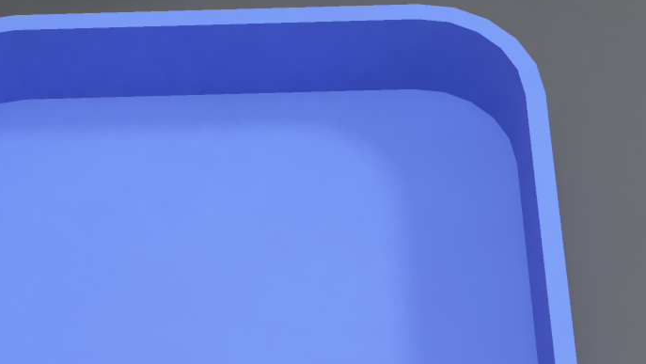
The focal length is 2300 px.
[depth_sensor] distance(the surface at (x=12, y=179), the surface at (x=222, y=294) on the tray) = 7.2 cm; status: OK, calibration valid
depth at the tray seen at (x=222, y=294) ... 62.8 cm
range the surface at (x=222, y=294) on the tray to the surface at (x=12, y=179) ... 7.2 cm
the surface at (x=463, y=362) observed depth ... 61.6 cm
